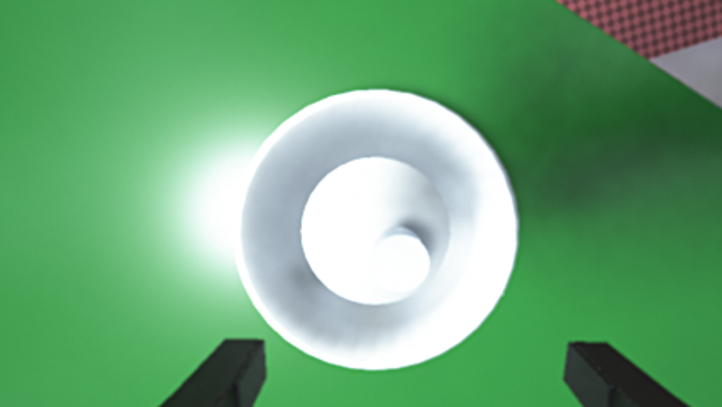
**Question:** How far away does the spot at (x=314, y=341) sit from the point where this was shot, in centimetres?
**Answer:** 22.4 centimeters.

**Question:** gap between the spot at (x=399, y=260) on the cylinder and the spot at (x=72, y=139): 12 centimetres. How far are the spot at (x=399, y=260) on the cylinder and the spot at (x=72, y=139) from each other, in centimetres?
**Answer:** 12 centimeters.

